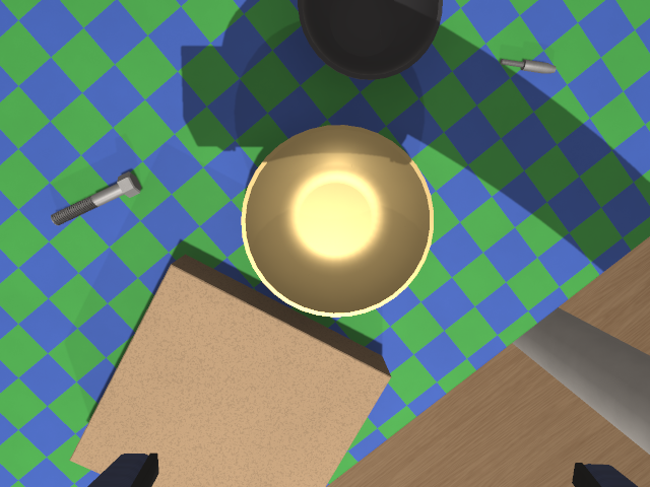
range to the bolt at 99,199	34.4 centimetres.
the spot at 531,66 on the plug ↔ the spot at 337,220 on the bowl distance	19 centimetres.
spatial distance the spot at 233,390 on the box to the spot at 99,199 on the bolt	17.6 centimetres.
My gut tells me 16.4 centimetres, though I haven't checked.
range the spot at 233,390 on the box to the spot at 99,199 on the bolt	17.6 centimetres.
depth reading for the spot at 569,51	35.6 centimetres.
